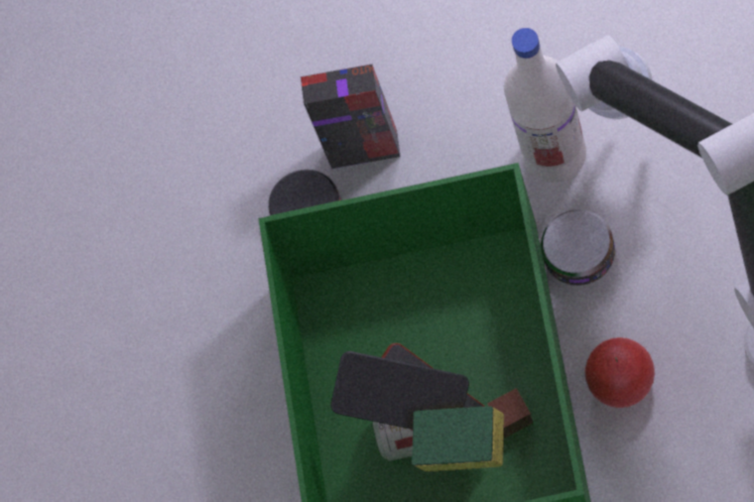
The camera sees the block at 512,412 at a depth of 11.1 ft.
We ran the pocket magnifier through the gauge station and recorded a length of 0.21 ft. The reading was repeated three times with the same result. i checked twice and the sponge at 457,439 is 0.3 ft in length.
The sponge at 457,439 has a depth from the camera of 9.6 ft.
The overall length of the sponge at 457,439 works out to 0.3 ft.
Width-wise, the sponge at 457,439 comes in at 0.2 ft.
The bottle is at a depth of 10 ft.
